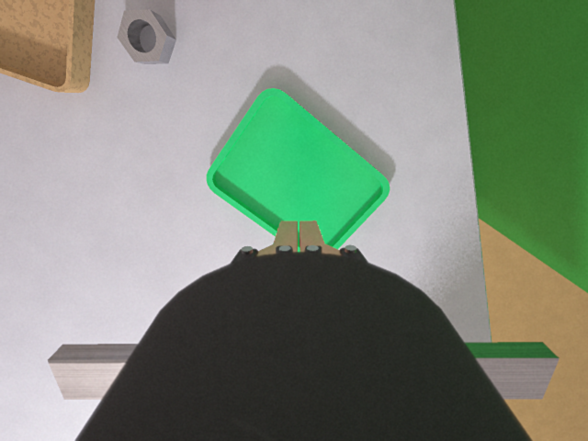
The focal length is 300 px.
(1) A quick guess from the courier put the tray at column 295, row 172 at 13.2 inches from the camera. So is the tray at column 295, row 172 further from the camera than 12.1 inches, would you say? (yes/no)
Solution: no
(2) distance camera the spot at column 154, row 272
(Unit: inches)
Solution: The spot at column 154, row 272 sits about 12.2 inches away.
